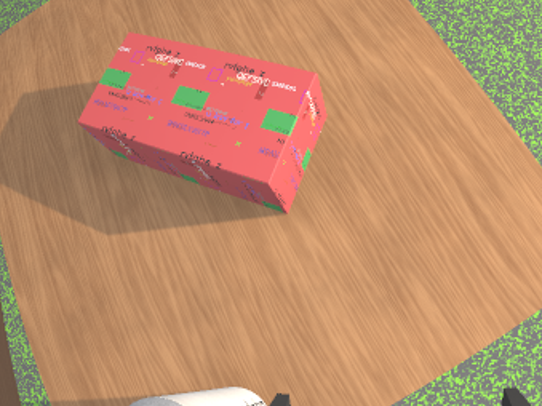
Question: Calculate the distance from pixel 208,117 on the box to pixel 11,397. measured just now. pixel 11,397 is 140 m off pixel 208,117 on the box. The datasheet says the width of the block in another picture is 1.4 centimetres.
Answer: About 138 centimetres, going by the photo. Is 140 m a typo?

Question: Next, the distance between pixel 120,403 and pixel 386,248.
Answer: 24 centimetres

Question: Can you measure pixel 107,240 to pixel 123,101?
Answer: 12 centimetres

